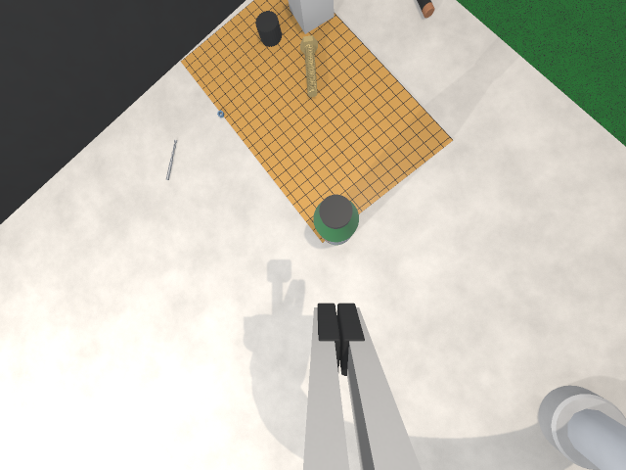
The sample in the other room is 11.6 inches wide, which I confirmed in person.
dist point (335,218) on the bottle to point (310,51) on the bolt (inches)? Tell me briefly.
Roughly 12.6 inches.

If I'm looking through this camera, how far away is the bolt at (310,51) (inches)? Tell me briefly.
14.7 inches.

